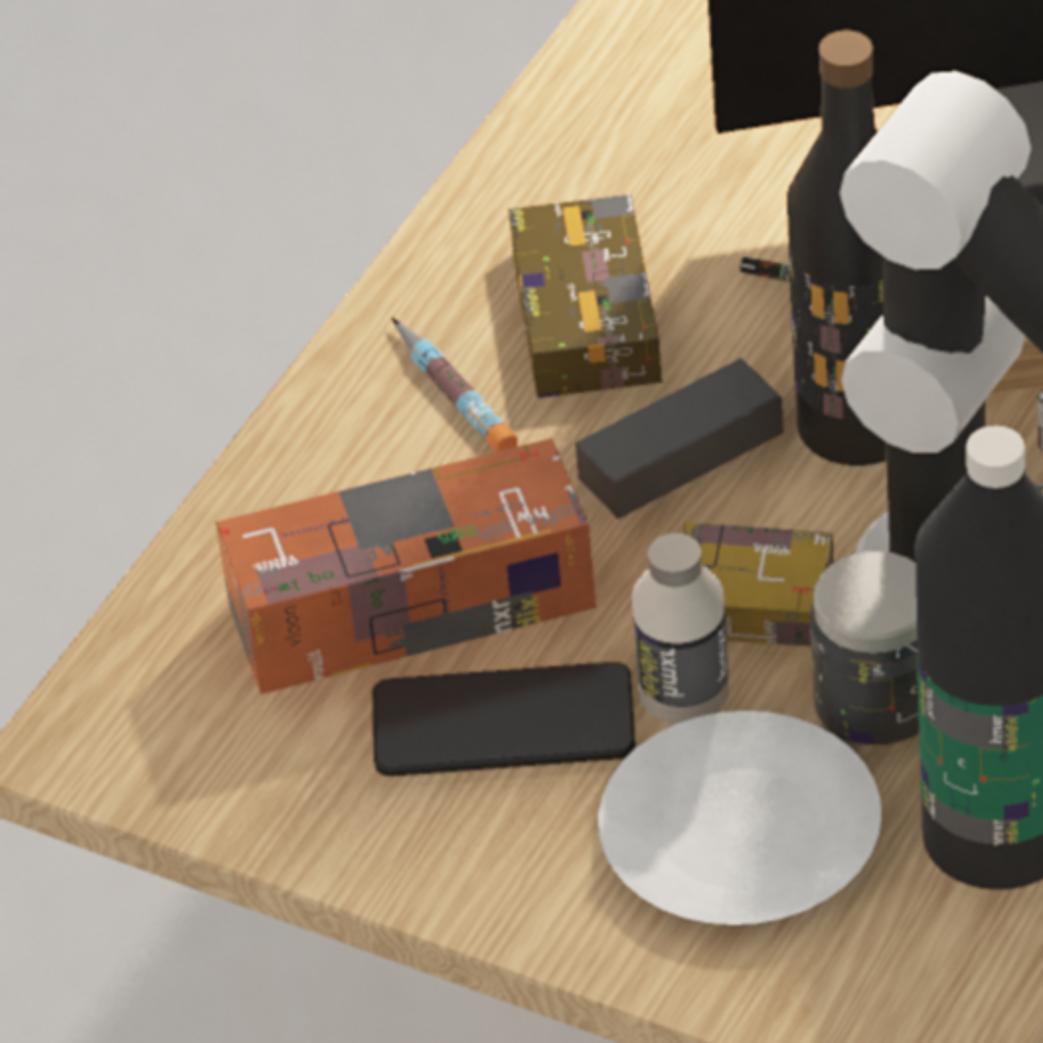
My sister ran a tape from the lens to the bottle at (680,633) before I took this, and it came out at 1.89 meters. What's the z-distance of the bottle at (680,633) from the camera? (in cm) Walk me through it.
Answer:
Distance from the camera ~ 189.0 cm (from the question)
No estimate is needed, so the answer is 189.0 cm.
